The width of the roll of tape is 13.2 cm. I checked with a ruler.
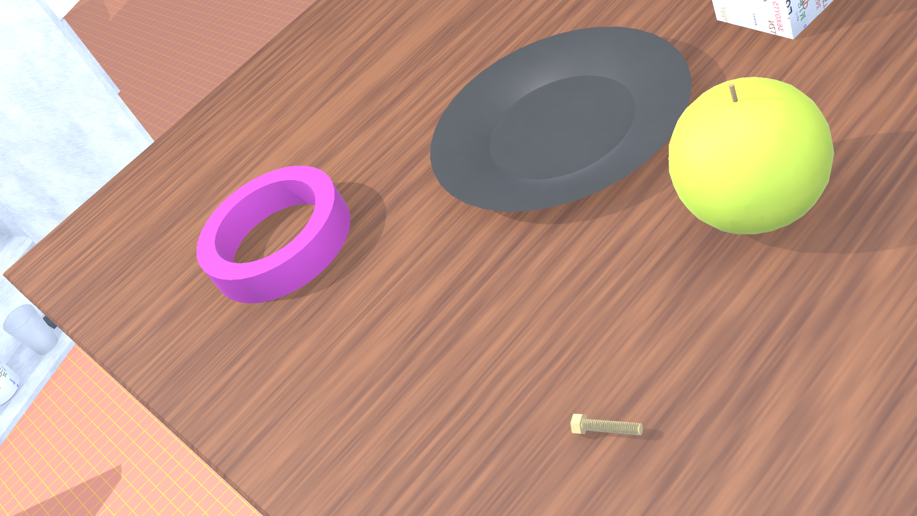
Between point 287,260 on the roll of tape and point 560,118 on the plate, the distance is 26.2 cm.
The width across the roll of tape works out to 13.2 cm.
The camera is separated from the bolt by 63.3 cm.
